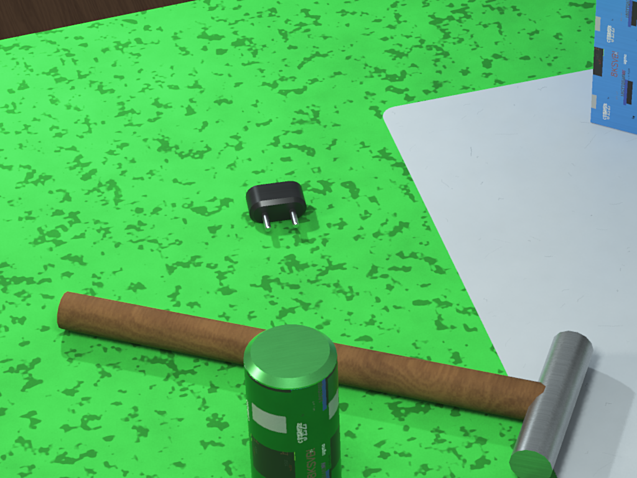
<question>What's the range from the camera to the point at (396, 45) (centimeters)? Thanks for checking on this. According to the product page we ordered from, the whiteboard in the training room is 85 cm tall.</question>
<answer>186</answer>
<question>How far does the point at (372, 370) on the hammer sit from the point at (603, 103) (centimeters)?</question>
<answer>32</answer>
